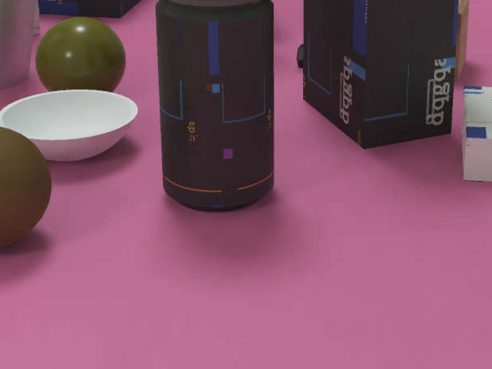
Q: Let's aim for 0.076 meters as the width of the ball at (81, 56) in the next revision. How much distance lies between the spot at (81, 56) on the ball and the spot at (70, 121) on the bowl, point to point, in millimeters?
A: about 43 mm
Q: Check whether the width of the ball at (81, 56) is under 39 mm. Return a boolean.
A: false
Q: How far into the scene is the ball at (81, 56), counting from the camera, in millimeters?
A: about 669 mm
